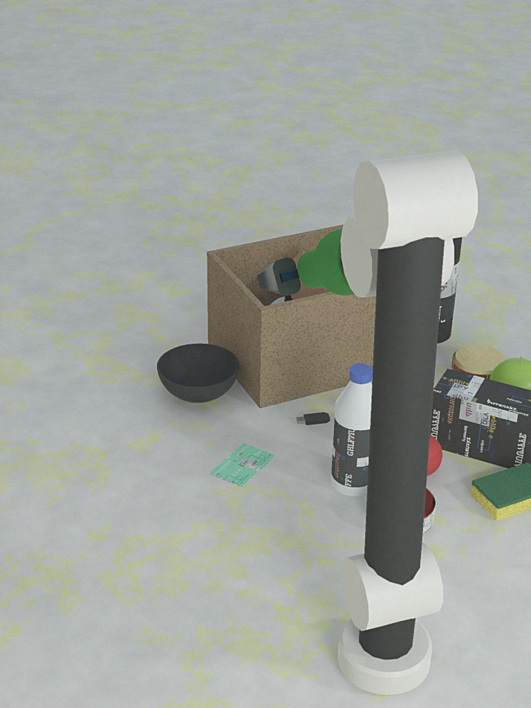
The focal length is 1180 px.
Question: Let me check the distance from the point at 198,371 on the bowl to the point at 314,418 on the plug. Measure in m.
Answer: 0.21

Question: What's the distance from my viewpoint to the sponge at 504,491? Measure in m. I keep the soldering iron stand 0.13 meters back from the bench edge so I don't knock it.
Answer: 1.56

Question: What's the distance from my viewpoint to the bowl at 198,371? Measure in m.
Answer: 1.83

